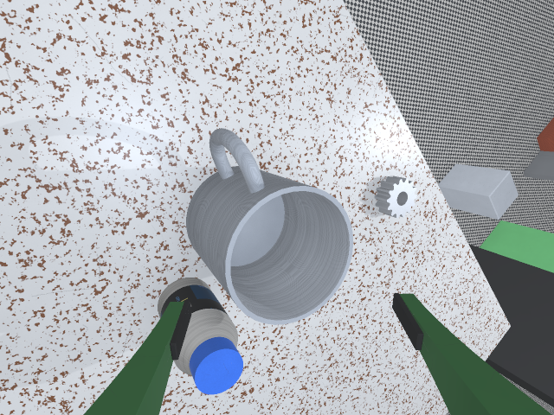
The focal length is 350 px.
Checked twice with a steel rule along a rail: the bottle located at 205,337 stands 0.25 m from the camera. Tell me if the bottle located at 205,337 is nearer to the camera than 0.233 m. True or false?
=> false
